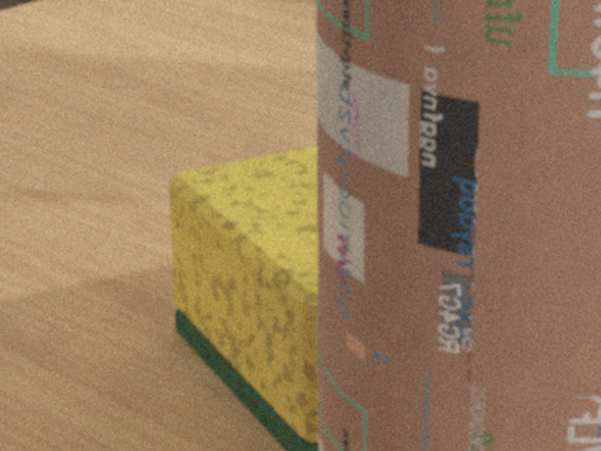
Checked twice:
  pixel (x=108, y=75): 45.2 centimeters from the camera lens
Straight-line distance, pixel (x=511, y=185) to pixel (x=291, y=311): 8.7 centimeters.
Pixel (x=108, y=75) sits 45.2 centimeters from the camera.
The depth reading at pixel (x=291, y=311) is 25.8 centimeters.
